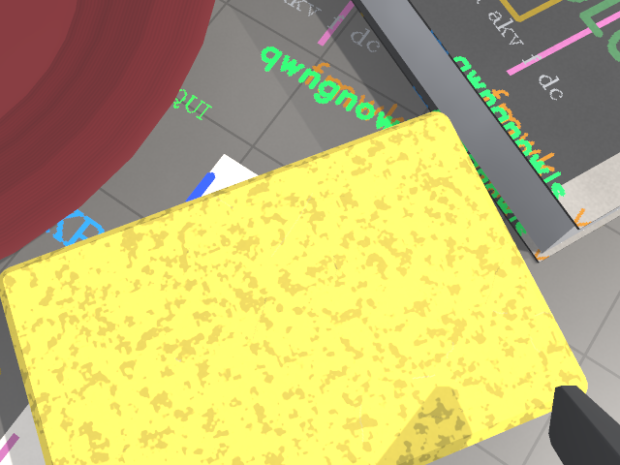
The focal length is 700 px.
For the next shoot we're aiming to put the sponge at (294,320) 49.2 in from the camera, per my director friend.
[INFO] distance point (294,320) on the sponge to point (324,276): 0.4 in
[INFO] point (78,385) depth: 5.4 in
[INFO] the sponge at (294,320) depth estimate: 5.6 in
